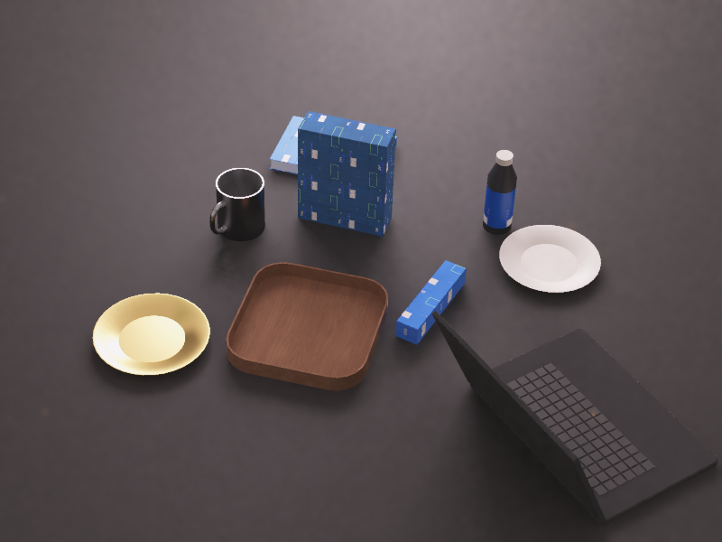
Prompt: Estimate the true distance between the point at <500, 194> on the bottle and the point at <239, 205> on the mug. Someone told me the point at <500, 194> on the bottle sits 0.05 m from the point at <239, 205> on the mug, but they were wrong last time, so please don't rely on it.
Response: ~0.46 m

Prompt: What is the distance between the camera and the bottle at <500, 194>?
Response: ~2.75 m

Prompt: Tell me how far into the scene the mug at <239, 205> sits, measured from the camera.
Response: ~2.73 m

